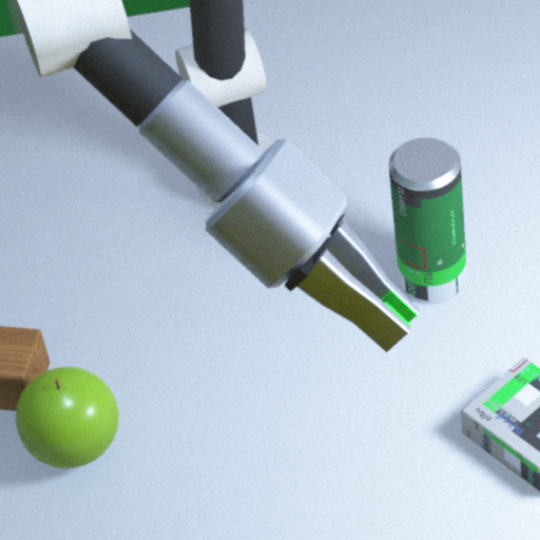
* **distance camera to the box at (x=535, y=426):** 1.5 m
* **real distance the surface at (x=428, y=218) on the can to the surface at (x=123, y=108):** 0.4 m
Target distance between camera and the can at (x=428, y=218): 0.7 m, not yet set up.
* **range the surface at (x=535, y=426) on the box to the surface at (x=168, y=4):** 1.8 m
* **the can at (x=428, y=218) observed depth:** 1.6 m
